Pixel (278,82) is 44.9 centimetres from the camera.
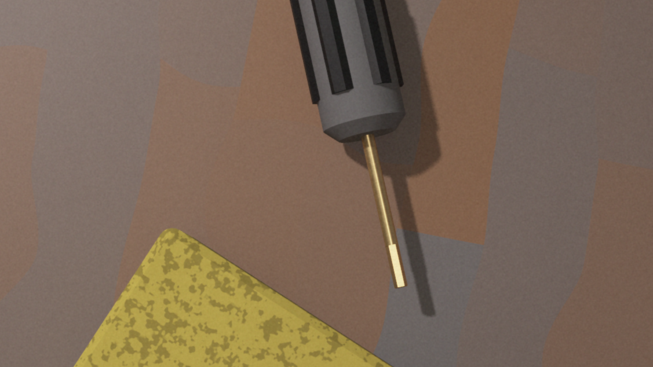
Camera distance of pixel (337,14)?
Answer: It's 42.4 centimetres away.
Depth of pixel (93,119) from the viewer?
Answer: It's 44.9 centimetres away.
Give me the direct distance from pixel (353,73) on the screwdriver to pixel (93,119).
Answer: It comes to 8.5 centimetres.
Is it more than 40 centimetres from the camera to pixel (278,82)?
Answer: Yes.
